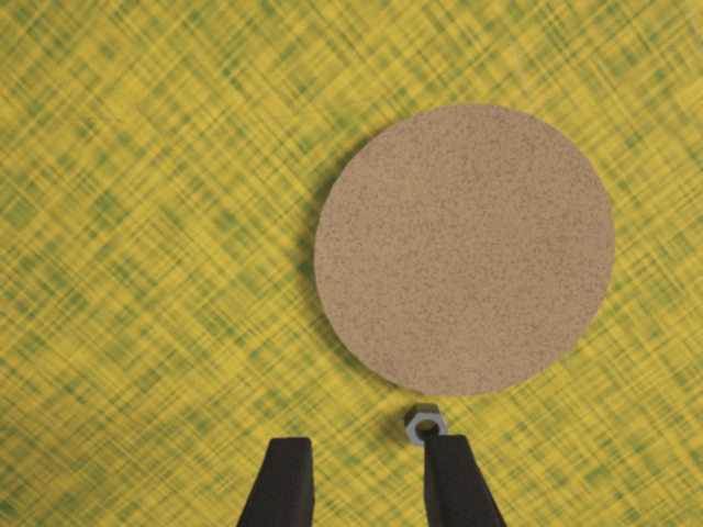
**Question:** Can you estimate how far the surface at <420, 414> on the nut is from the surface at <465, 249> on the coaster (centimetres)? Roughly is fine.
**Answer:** 6 cm

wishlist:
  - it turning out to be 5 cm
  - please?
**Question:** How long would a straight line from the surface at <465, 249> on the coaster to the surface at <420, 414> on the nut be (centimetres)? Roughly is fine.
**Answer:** 6 cm

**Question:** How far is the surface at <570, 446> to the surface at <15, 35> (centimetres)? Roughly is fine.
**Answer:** 22 cm

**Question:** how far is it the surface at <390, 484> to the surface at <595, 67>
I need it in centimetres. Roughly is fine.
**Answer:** 15 cm

